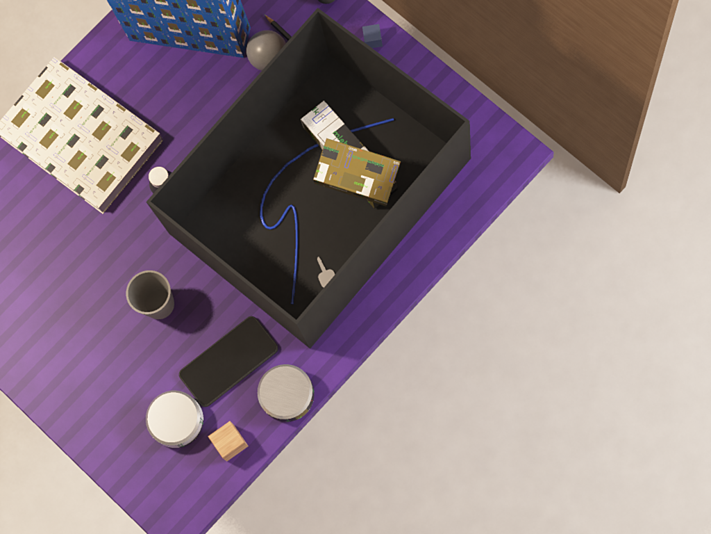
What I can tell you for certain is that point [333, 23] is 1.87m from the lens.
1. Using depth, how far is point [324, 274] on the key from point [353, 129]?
0.2m.
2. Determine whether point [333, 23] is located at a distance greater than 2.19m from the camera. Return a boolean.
False
